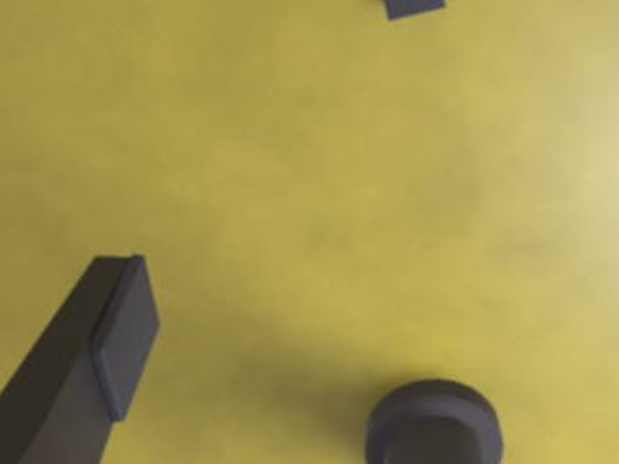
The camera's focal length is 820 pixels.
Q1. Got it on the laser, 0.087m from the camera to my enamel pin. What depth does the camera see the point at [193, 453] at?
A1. 0.561m.

